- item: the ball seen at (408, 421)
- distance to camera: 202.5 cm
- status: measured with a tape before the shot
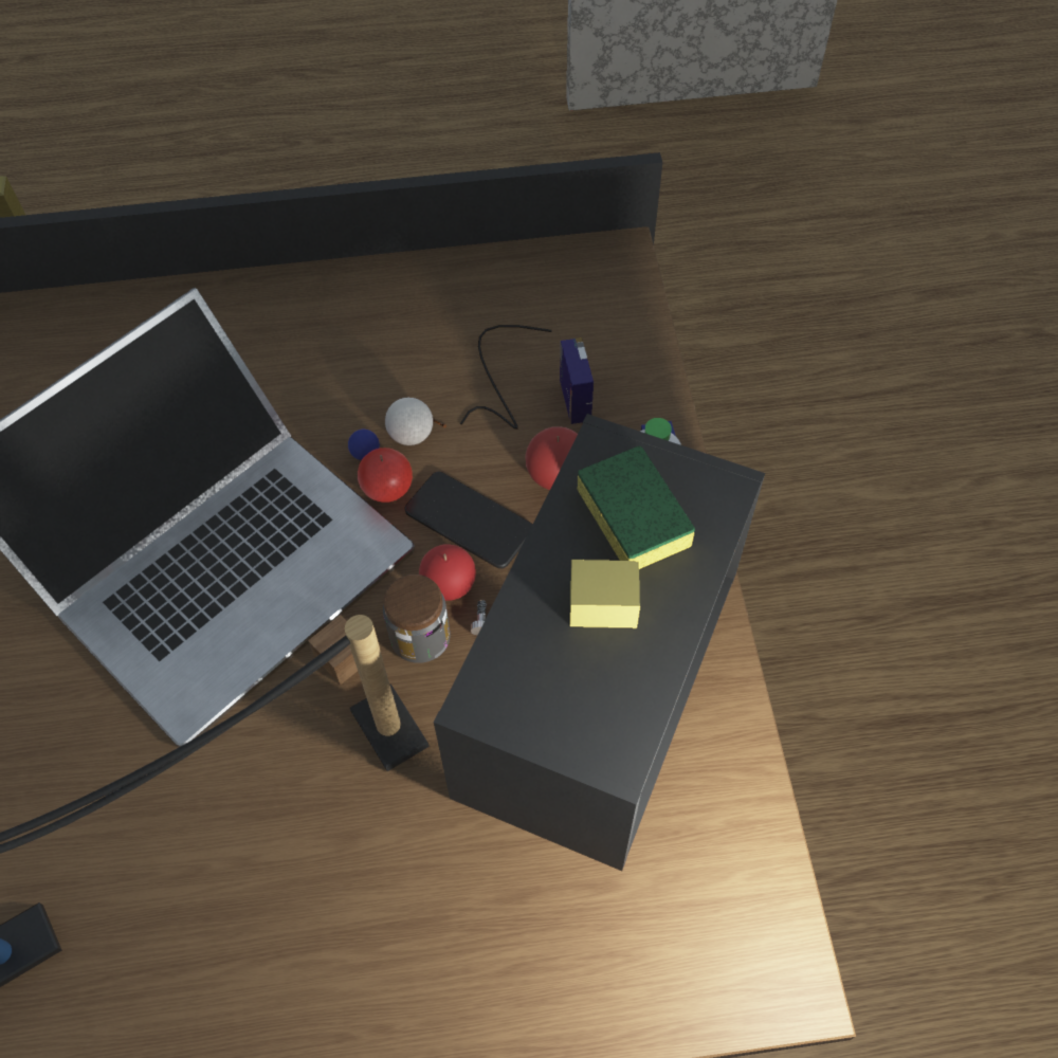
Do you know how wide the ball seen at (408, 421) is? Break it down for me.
Depth = 202.5 cm (as stated)
Endpoints: (385, 421), (432, 421)
Apparent size = 432 − 385 = 47 px
Focal length ≈ 1160 px
Physical size = depth × apparent size ÷ focal length = 202.5 × 47 ÷ 1160 = 8.2 cm
